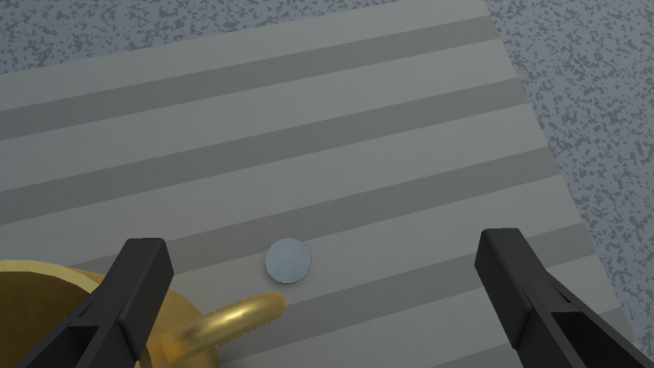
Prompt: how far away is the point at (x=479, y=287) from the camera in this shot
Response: 8.2 inches

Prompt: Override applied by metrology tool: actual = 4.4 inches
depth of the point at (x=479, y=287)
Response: 4.4 inches

